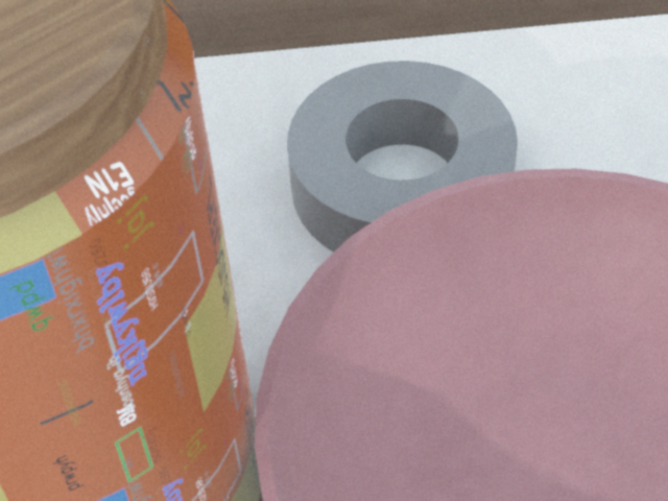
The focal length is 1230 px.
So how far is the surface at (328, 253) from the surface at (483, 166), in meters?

0.05m

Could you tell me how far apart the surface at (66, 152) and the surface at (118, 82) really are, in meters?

0.012m

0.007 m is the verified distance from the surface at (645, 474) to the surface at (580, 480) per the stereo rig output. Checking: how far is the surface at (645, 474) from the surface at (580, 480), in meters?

0.007m

